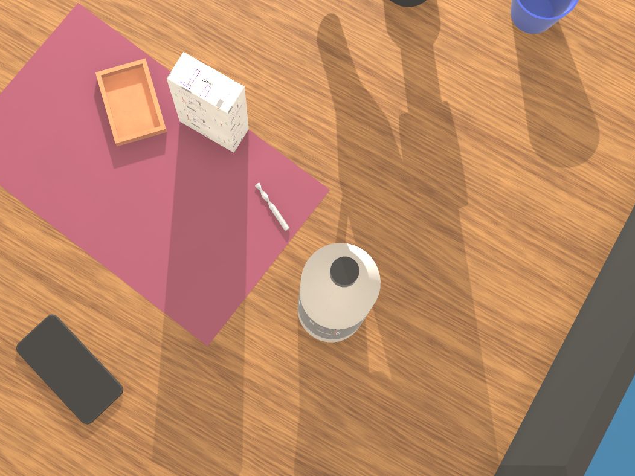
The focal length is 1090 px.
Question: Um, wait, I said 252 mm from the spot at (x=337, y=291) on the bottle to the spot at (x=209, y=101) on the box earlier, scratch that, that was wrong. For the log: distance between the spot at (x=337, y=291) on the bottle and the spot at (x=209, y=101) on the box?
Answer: 302 mm.

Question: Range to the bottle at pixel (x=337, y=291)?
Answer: 1150 mm.

